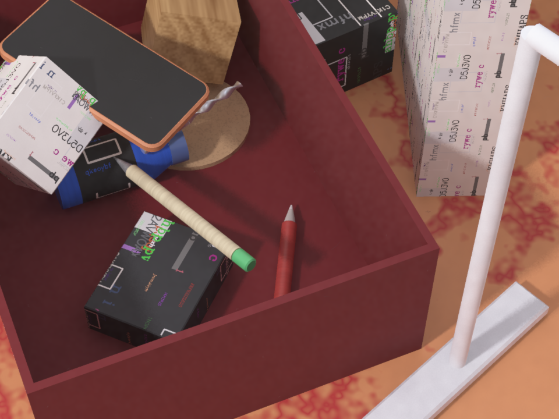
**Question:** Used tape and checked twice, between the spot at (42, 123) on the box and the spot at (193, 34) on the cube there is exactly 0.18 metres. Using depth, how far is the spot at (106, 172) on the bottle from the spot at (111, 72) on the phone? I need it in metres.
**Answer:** Straight line: 0.086 metres.

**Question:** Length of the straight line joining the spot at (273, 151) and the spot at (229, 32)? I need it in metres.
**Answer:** 0.111 metres

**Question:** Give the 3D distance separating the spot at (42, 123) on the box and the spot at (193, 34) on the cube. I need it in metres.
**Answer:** No need to estimate: it's 0.18 metres.

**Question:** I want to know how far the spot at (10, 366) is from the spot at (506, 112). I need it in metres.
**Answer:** Straight line: 0.464 metres.

